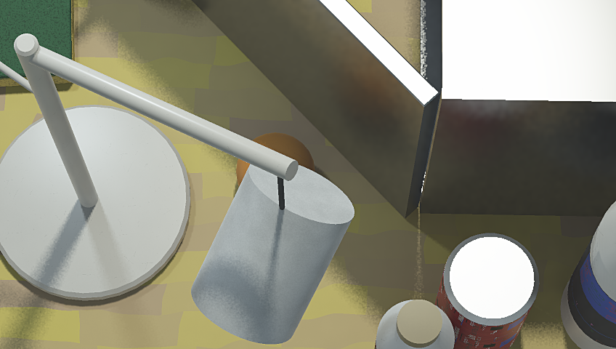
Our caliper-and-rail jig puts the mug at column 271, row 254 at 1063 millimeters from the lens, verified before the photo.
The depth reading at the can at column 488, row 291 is 1211 millimeters.
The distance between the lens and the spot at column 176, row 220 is 1340 millimeters.
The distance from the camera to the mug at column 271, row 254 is 1063 millimeters.
